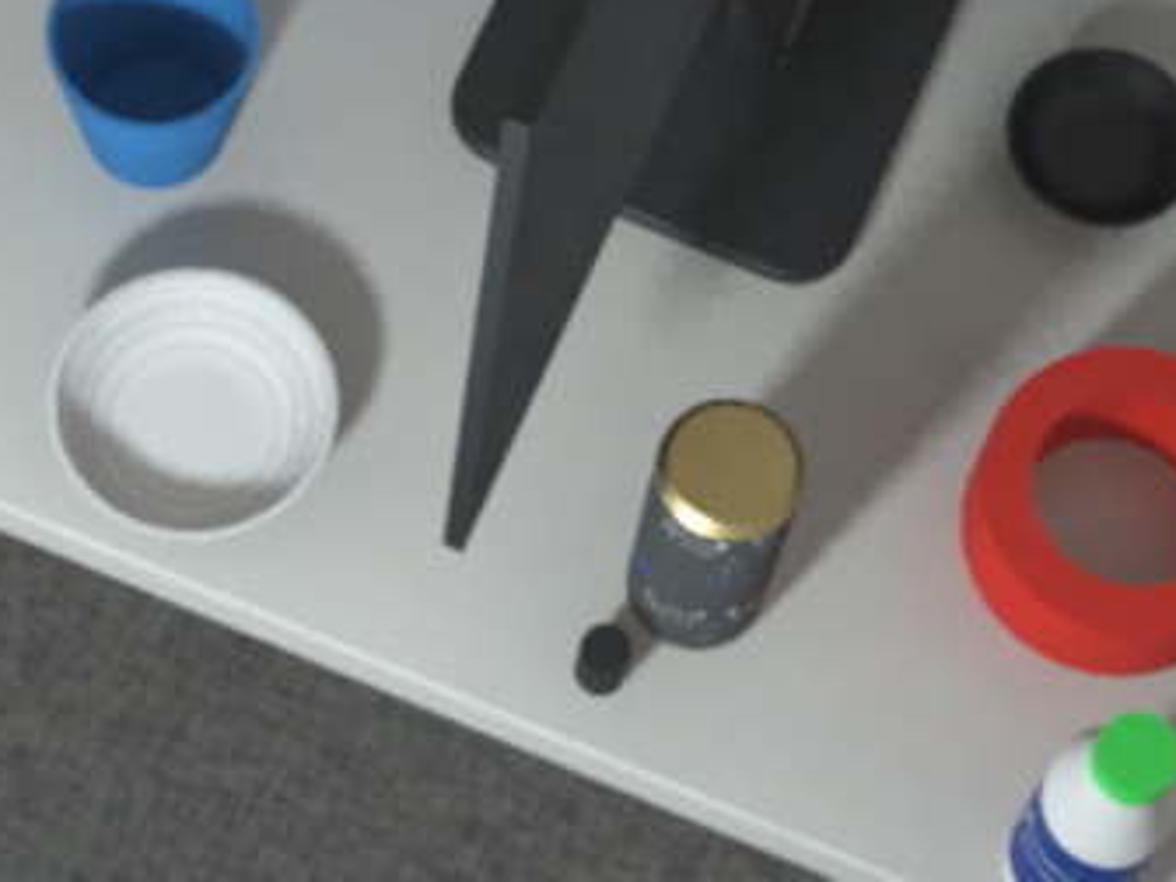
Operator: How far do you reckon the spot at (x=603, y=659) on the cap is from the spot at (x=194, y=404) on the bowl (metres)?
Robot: 0.19
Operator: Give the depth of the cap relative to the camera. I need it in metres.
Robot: 1.66
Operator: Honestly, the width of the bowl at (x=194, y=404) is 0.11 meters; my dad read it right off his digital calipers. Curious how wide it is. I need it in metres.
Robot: 0.11
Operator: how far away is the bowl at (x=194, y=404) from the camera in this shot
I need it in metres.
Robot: 1.77
